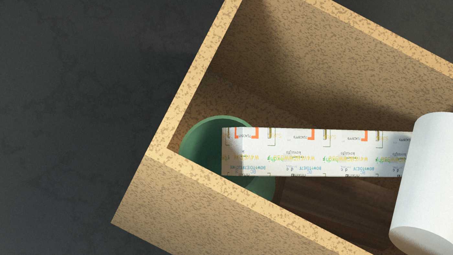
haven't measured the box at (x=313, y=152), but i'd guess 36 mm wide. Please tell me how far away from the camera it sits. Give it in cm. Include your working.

True size: about 4.0 cm
Opposite edges: (316, 176), (317, 129)
Size in pixels = sqrt((317 - 316)^2 + (176 - 129)^2) = 47 px
Focal length: about 1170 px
Depth = focal length * true size / size in pixels = 1170 * 4.0 / 47 = 99.6 cm
